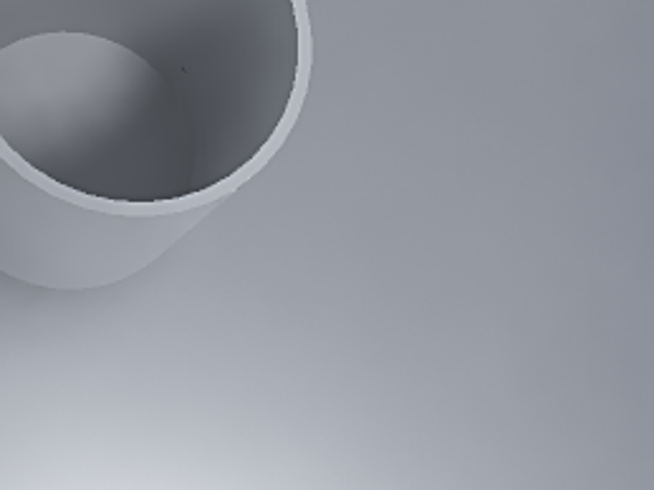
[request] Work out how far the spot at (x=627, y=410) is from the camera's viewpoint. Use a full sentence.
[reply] The camera sees the spot at (x=627, y=410) at a depth of 41.9 cm.
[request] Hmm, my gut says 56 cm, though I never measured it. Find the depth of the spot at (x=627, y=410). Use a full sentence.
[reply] The range from the camera to the spot at (x=627, y=410) is 41.9 cm.
